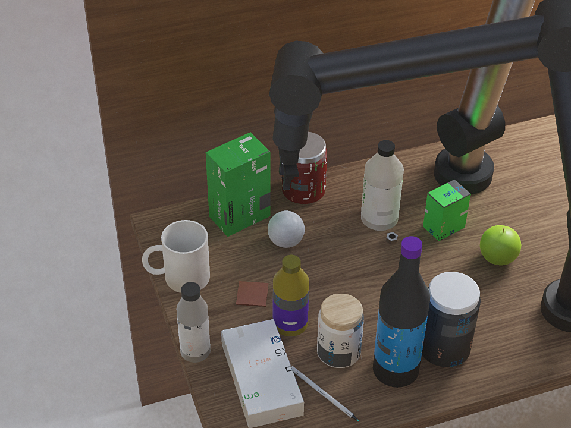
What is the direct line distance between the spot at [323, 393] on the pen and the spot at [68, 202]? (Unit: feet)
about 5.3 feet
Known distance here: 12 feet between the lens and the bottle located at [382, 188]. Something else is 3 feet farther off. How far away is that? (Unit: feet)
15 feet
